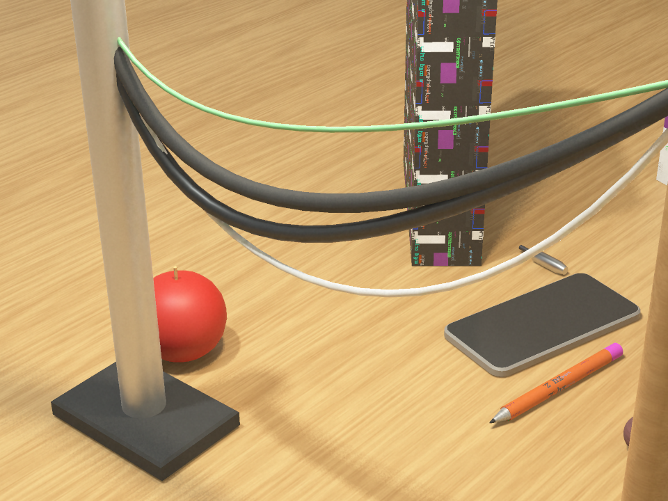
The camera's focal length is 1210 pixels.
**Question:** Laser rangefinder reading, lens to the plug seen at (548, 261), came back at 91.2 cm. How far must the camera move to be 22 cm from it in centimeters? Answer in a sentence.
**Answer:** Going by the figure you gave, it's 69.2 cm.

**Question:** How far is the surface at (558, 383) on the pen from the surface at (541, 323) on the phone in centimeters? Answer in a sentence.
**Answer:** I get 7 cm.

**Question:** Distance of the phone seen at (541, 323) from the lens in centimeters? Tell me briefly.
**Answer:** 84.2 cm from the camera.

